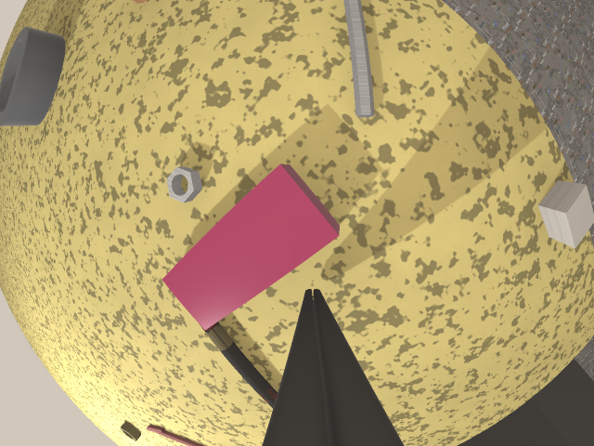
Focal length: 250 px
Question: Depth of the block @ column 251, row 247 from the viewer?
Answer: 103 millimetres.

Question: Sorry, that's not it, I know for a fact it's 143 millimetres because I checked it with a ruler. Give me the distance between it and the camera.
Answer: 143 millimetres.

